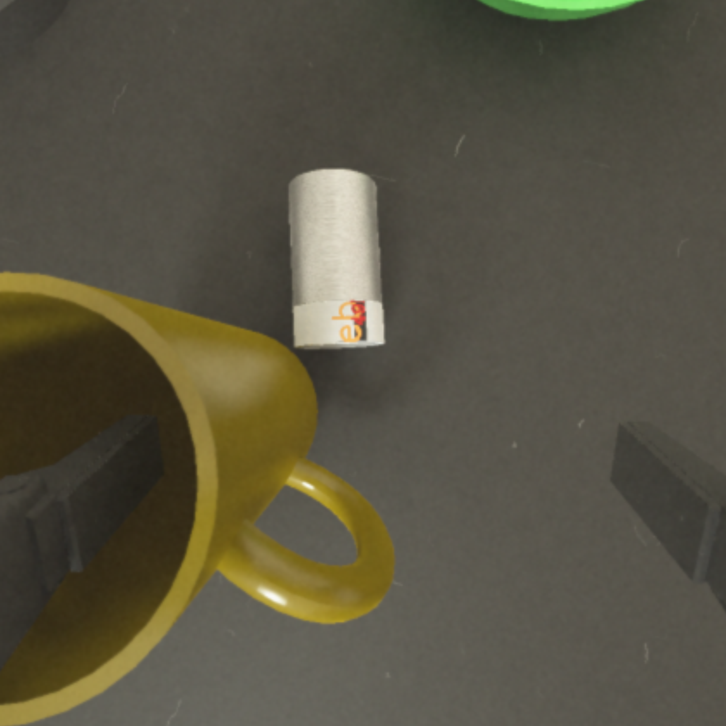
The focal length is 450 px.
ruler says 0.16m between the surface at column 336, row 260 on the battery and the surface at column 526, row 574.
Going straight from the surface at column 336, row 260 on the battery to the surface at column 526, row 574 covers 0.16m.
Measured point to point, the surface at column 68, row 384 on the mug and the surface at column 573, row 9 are 0.23m apart.
